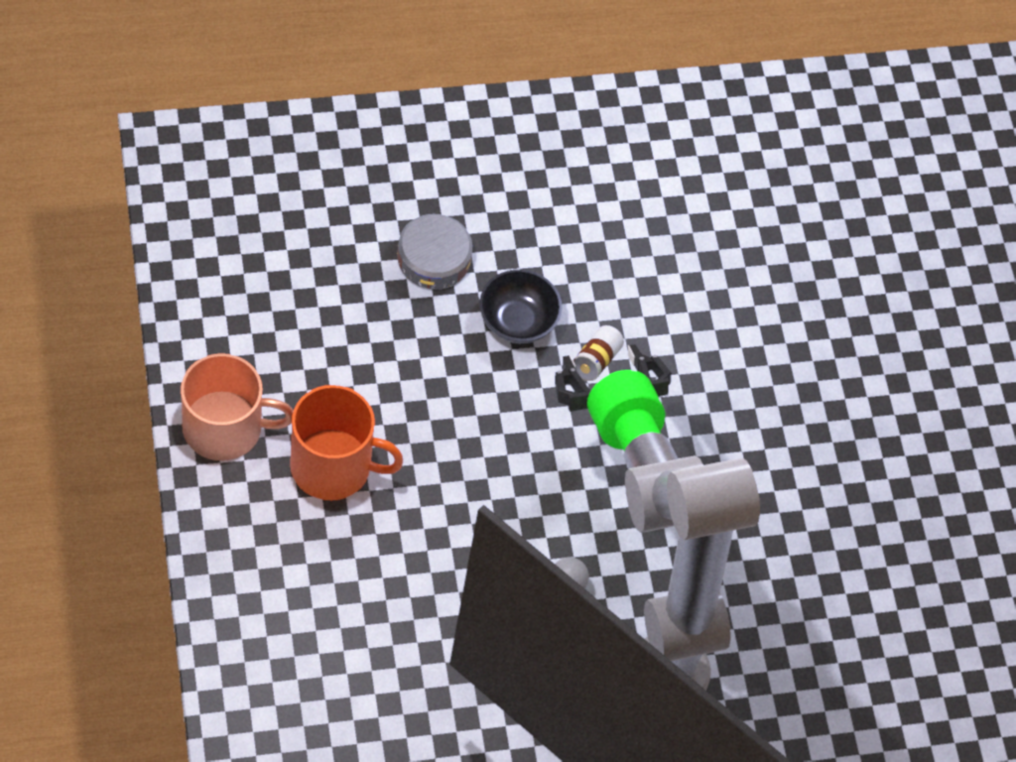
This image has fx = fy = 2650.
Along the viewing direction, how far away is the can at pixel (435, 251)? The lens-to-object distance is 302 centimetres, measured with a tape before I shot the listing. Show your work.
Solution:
Distance ≈ 302.0 cm (your figure)
So the depth is 302.0 cm.
